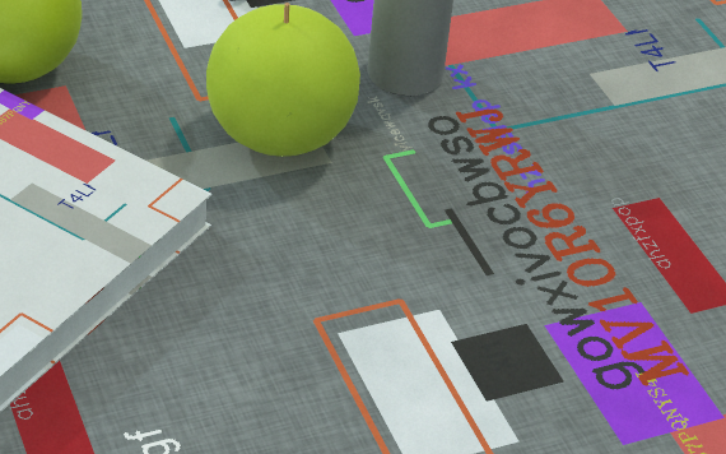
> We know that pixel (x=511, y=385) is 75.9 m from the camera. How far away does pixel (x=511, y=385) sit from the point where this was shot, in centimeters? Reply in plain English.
75.9 m can't be right. It looks like about 75.9 centimeters.
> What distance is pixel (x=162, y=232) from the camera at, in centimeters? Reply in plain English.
I'd say 78.6 centimeters.
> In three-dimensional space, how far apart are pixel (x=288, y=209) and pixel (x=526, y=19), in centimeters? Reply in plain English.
Estimated: 21.3 centimeters.
